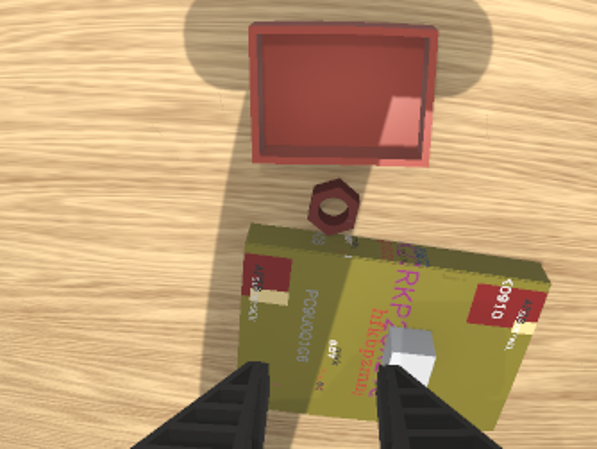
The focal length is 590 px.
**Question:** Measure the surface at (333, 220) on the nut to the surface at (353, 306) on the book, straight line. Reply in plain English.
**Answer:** Roughly 6.2 cm.

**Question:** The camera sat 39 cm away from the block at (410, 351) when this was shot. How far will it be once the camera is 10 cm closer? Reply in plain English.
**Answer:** That comes to 29 cm.

